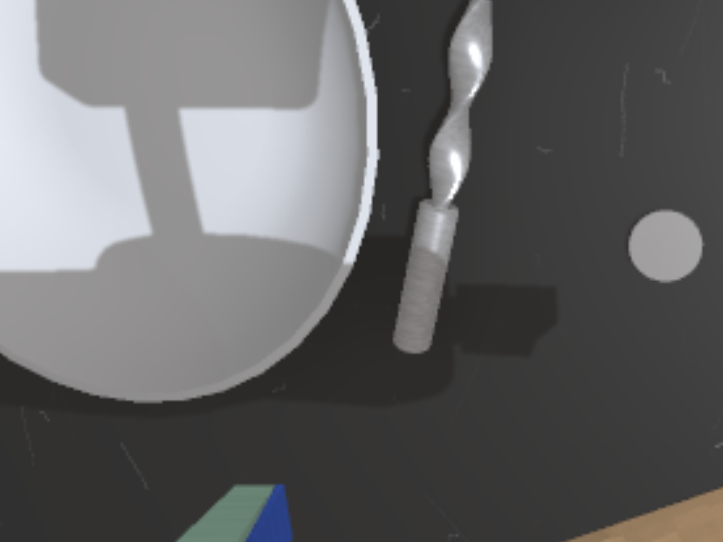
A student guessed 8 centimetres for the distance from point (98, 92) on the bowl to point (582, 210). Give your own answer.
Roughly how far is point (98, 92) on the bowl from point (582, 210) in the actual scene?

17 centimetres

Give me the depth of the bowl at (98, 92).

28 centimetres

